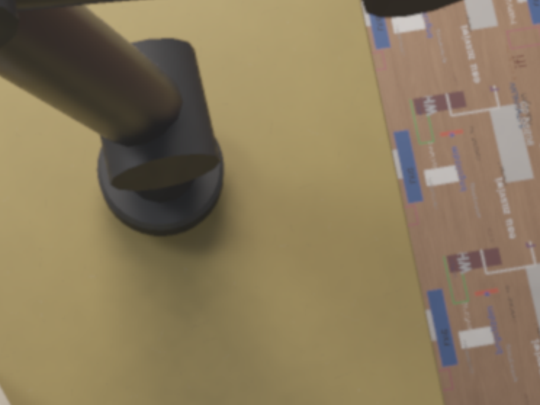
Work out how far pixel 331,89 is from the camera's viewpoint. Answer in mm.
1174

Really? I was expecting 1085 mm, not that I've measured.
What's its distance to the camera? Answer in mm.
1174

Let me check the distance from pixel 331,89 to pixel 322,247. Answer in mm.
146

